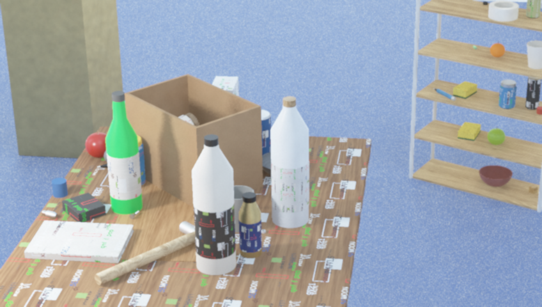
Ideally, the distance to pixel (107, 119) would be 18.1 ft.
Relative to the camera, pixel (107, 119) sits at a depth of 16.9 ft.
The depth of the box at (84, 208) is 8.8 ft.
